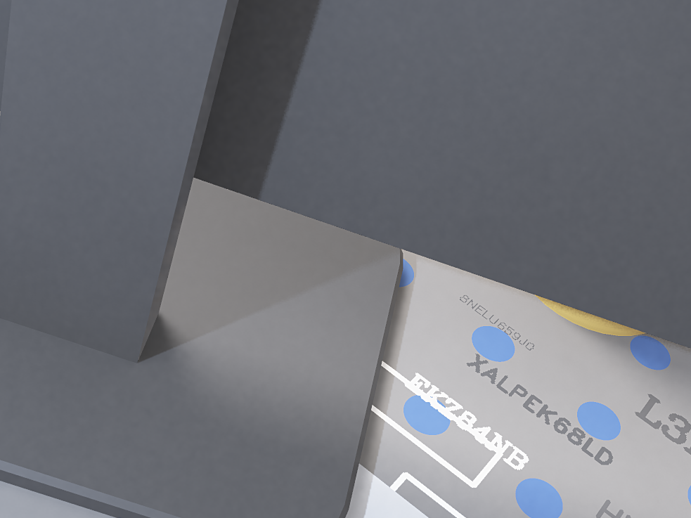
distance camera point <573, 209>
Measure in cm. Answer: Approx. 36.9 cm
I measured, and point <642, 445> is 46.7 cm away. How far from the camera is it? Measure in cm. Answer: 46.7 cm
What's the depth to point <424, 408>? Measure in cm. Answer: Approx. 45 cm
